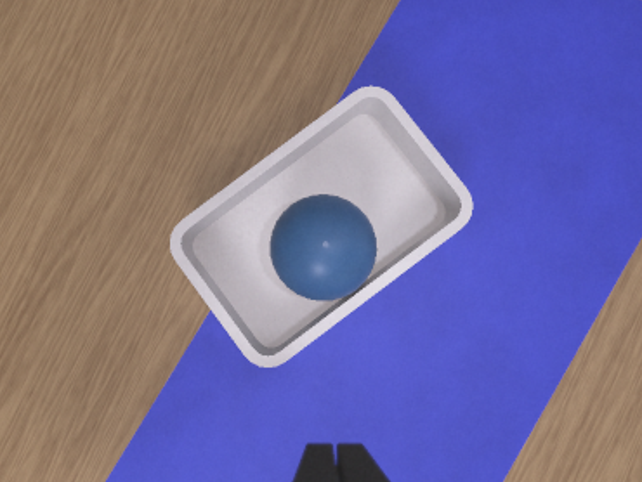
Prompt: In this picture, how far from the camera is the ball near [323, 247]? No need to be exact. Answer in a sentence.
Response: The distance between the lens and the ball near [323, 247] is 28 cm.

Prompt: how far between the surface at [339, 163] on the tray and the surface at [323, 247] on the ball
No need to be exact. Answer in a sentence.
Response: The vector from the surface at [339, 163] on the tray to the surface at [323, 247] on the ball has a length of 9 cm.

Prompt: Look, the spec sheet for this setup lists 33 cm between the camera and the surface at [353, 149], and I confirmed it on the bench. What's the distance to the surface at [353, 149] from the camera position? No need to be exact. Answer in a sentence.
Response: The distance from the camera to the surface at [353, 149] is 33 cm.

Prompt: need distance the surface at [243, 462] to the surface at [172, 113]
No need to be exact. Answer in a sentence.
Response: The distance from the surface at [243, 462] to the surface at [172, 113] is 24 cm.

